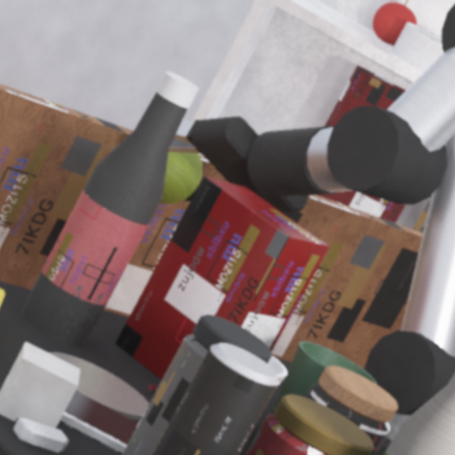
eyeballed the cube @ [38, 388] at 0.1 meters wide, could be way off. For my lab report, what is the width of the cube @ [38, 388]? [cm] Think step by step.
Distance ≈ 183.4 cm
Endpoints: (8, 375), (67, 405)
Apparent span = √((67 - 8)² + (405 - 375)²) = 66 px
Focal length ≈ 2560 px
Real span = distance × apparent span / focal length = 183.4 × 66 / 2560 = 4.7 cm
